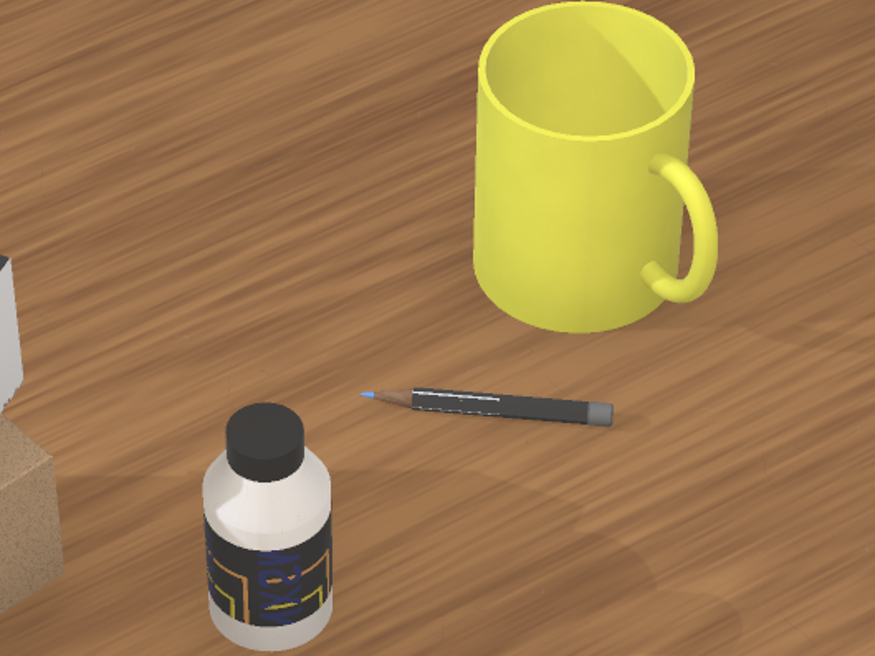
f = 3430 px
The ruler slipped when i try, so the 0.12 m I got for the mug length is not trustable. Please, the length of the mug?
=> around 0.14 m
